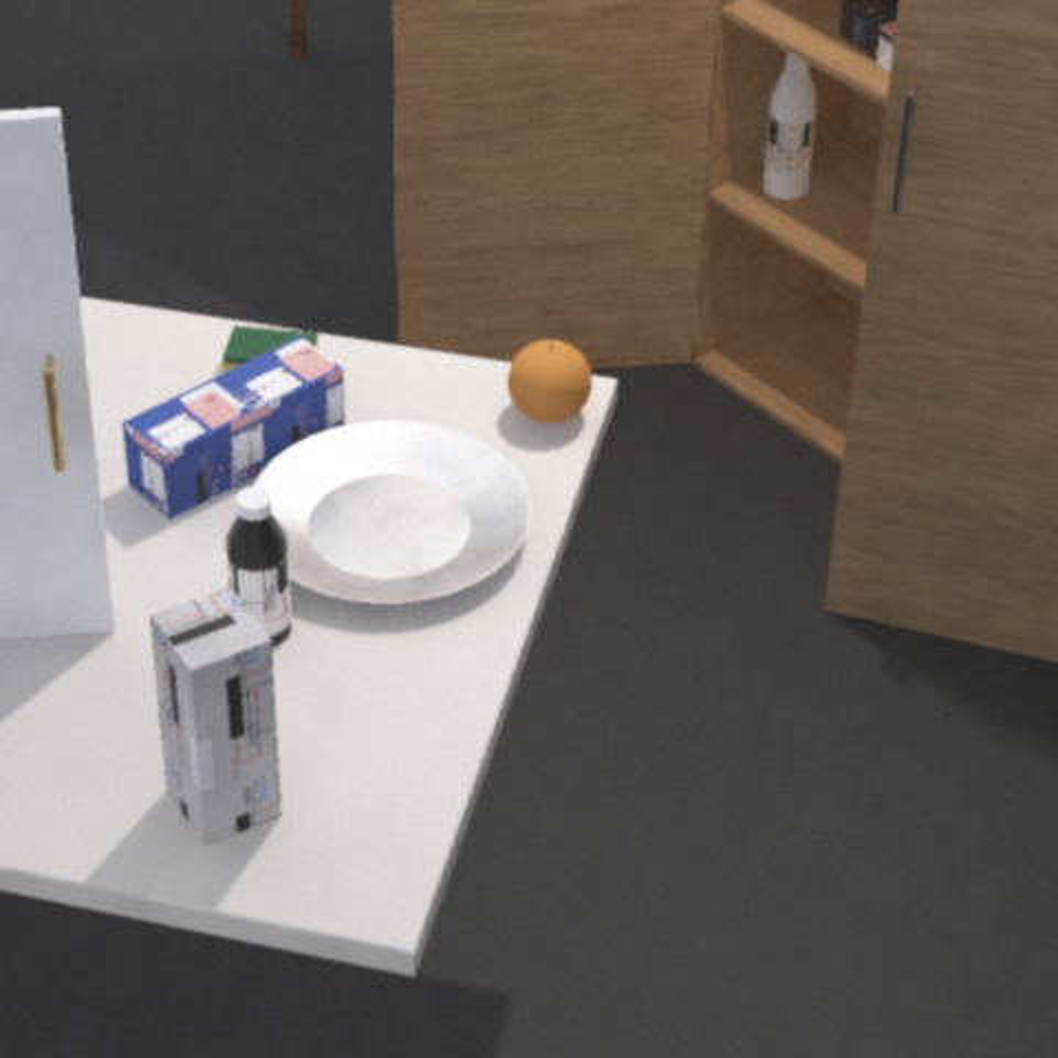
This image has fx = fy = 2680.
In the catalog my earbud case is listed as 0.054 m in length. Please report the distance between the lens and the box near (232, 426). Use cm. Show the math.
True size ≈ 22.6 cm
Opposite edges: (129, 479), (342, 372)
Size in the image = √((342 − 129)² + (479 − 372)²) = 238 px
Distance from the camera = focal length × true size / size in the image = 2680 × 22.6 / 238 = 254.5 cm
